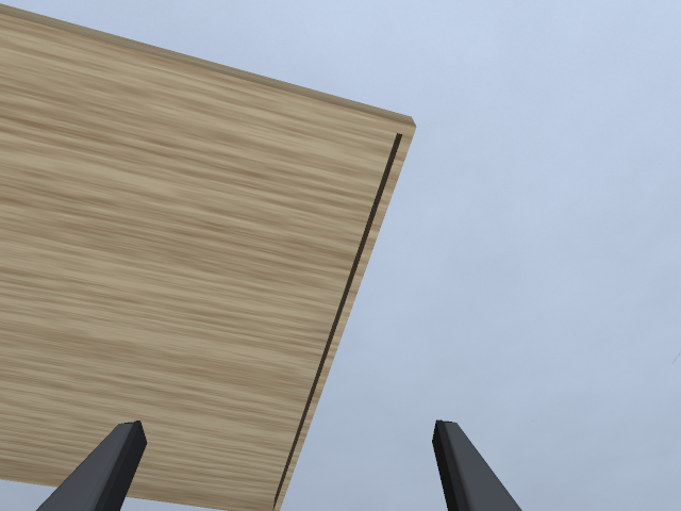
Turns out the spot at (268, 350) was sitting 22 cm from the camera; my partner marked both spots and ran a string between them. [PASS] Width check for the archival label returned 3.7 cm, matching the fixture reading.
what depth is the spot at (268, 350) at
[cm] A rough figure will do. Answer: 22 cm
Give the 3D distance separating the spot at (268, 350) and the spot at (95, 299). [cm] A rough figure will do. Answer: 8 cm
